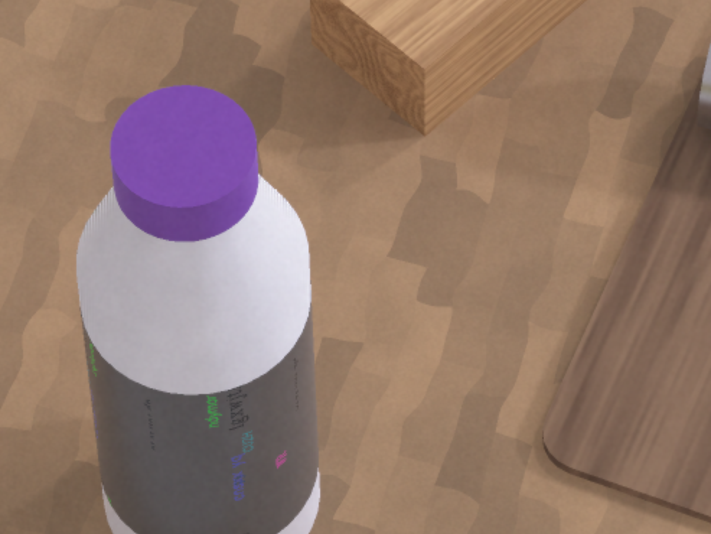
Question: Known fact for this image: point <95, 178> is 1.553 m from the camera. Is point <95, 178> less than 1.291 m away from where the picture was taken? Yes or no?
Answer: no

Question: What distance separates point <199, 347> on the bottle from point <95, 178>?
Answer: about 0.201 m

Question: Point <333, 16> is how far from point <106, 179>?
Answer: about 0.087 m

